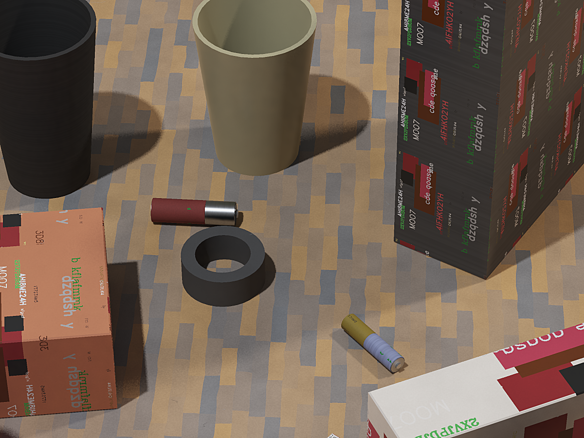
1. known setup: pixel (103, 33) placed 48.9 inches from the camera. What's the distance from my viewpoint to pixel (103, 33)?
48.9 inches
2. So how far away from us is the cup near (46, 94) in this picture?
42.6 inches
